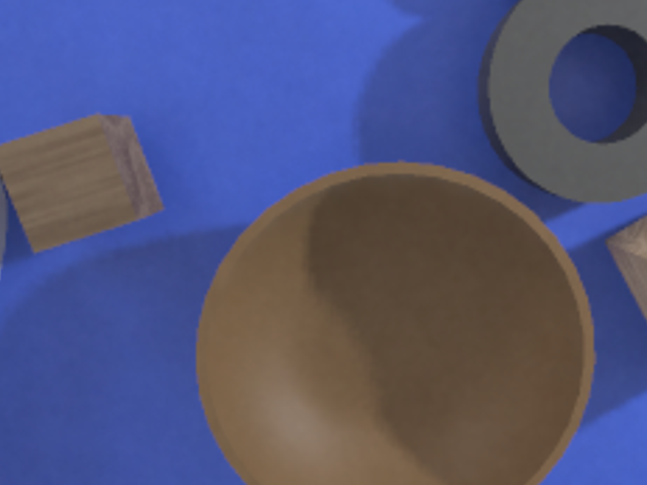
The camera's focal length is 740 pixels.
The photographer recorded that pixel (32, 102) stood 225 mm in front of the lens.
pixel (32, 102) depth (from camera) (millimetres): 225
